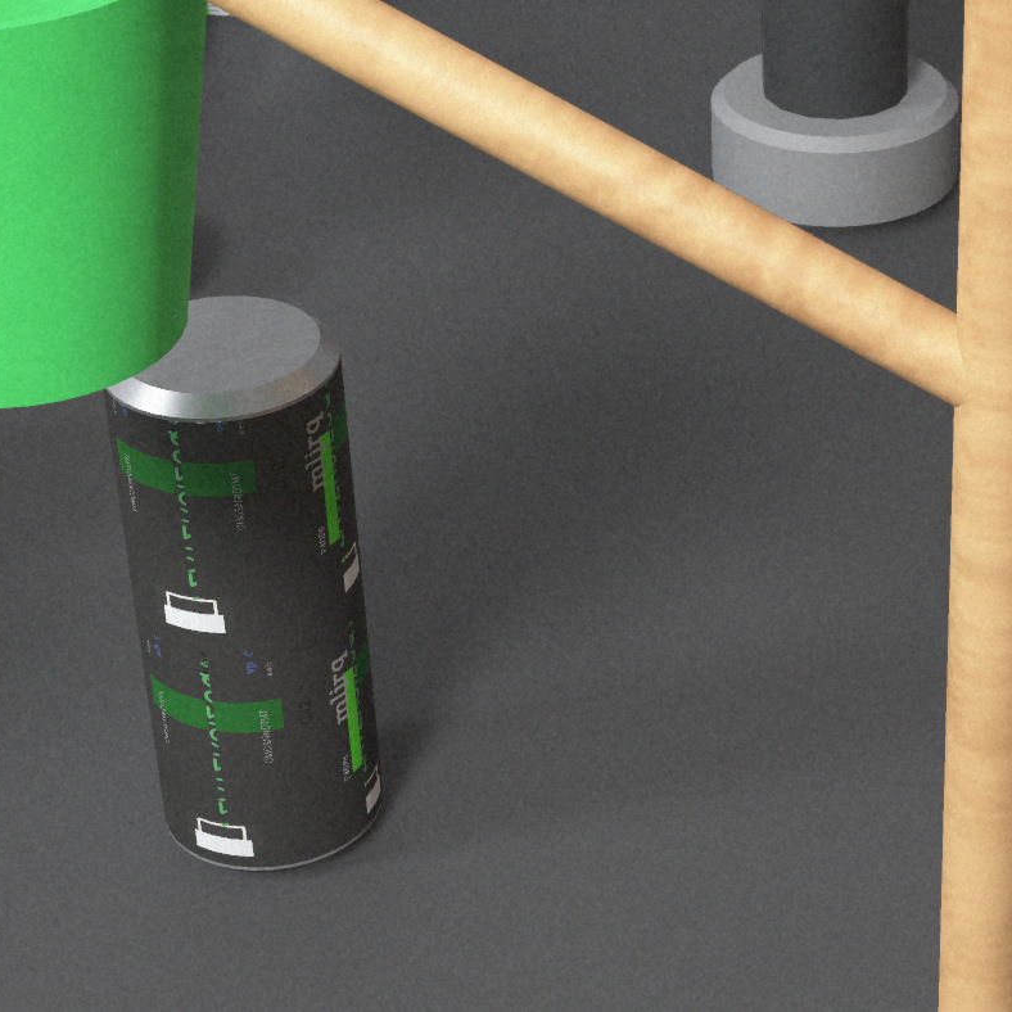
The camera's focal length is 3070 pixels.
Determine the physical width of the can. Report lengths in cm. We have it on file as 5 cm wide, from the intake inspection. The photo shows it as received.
5 cm

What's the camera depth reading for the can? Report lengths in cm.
66.6 cm

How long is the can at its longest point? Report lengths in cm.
13.3 cm

